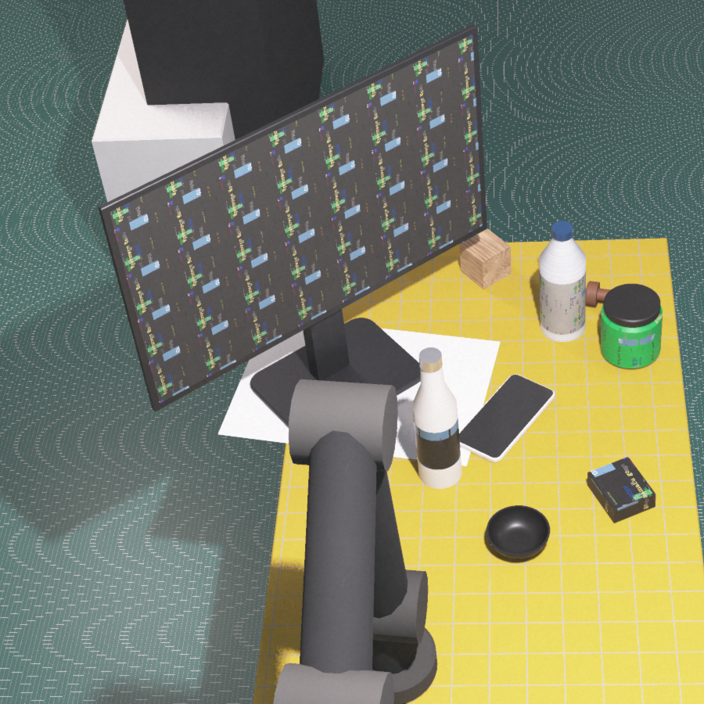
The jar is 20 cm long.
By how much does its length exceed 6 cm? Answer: 14 cm
